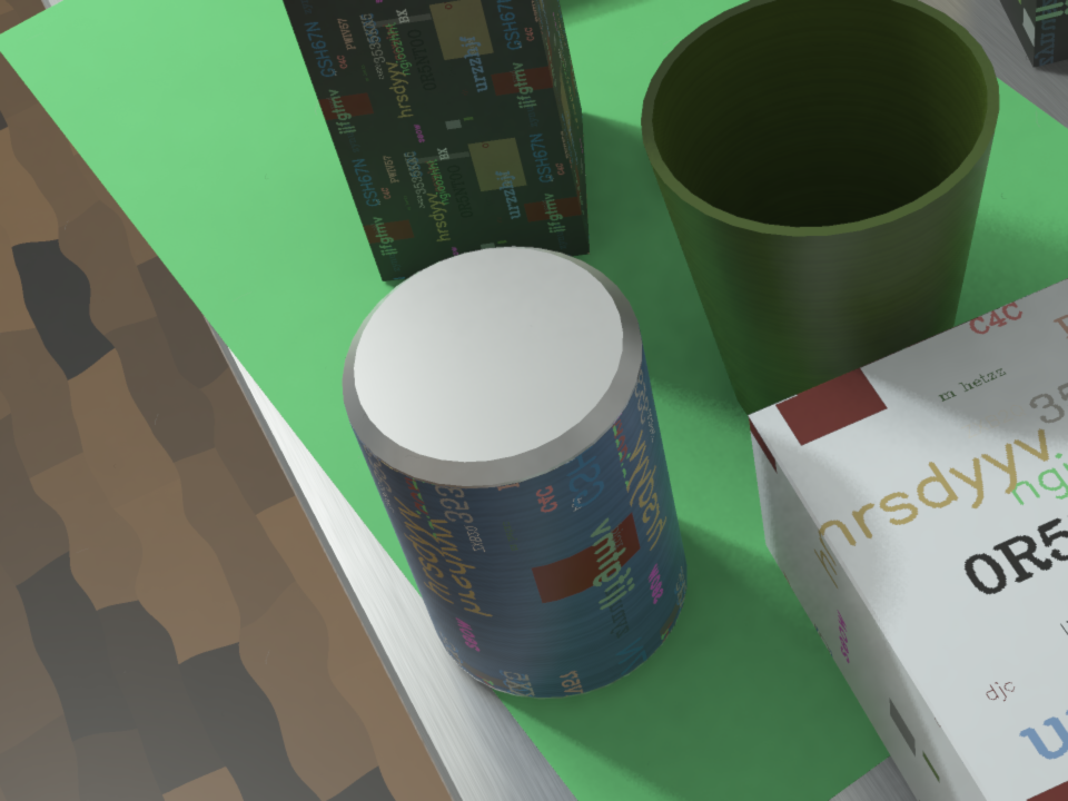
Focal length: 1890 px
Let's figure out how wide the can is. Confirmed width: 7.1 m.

That 7.1 m doesn't fit this picture. I'd estimate 7.1 centimetres.

